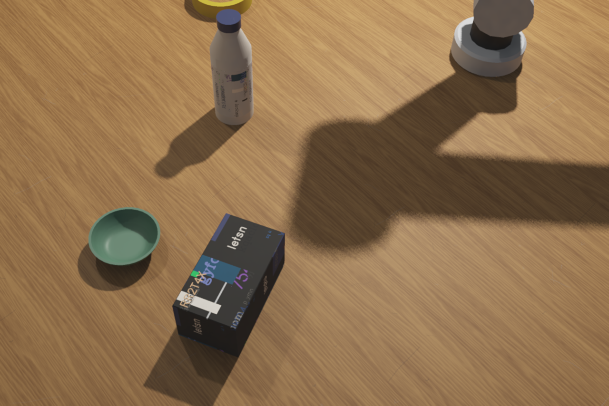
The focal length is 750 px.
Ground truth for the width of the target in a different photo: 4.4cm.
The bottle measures 5.1cm across.
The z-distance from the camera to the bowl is 89.5cm.
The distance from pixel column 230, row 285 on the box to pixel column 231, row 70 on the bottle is 29.6cm.
